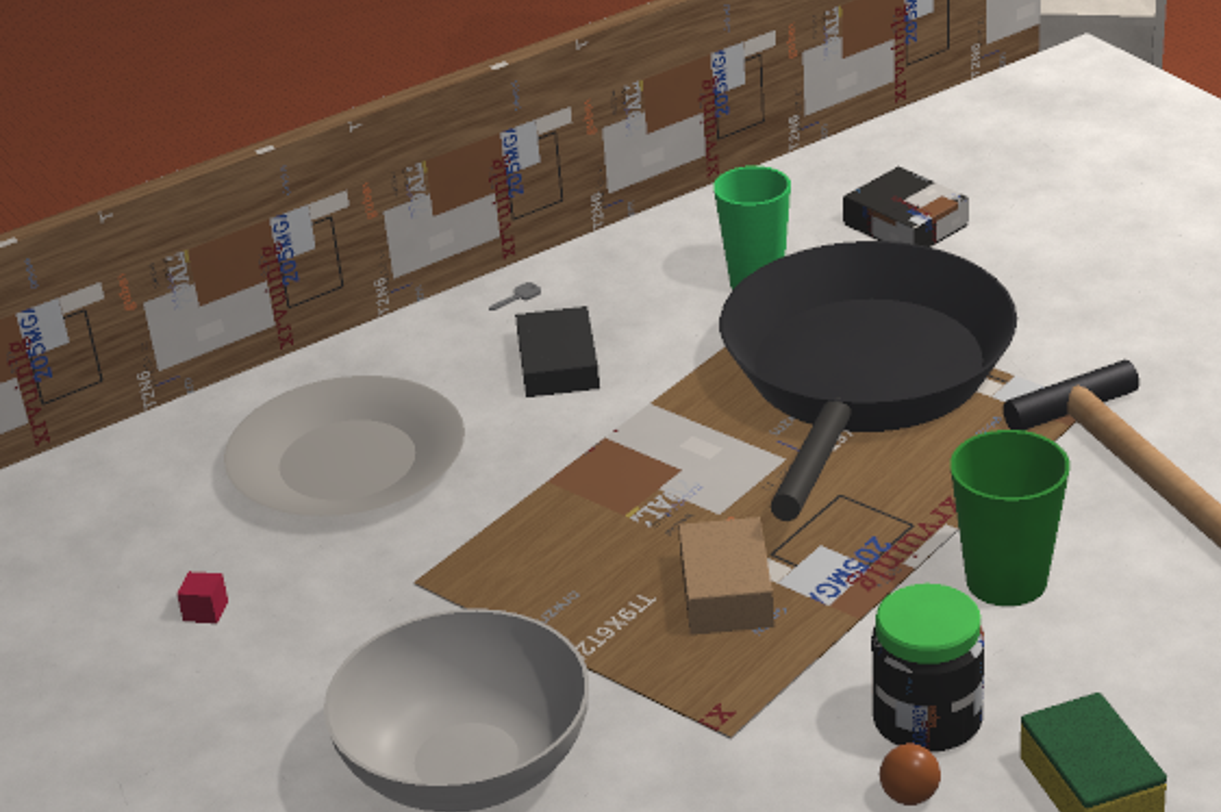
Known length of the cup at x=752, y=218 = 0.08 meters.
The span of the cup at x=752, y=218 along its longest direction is 0.08 meters.
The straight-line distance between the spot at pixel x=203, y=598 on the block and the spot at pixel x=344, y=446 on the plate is 0.21 meters.
